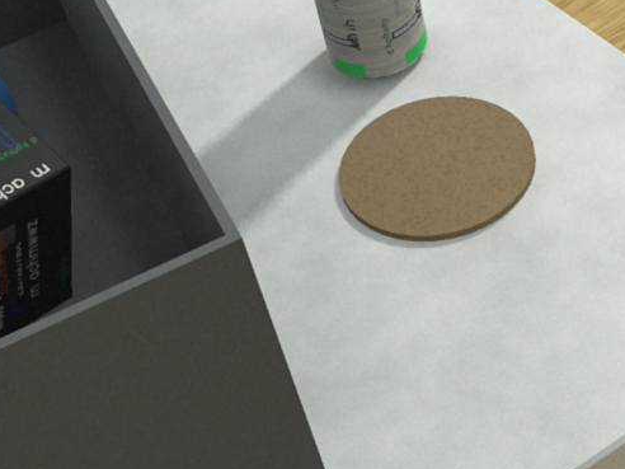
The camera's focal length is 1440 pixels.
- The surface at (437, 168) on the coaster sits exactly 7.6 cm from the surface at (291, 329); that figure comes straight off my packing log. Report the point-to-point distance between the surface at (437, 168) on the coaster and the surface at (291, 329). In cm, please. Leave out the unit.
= 7.6
